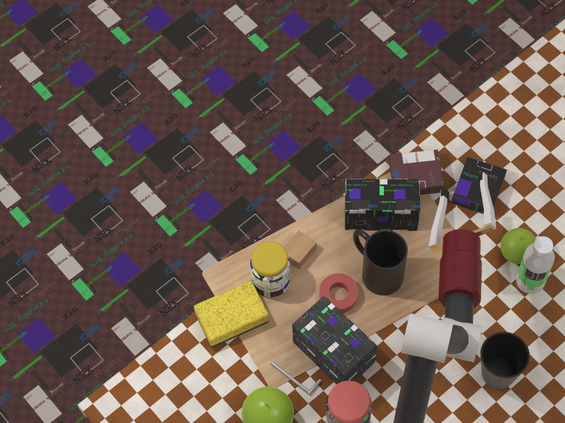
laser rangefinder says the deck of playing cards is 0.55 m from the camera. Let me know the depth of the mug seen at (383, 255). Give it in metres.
~2.27 m
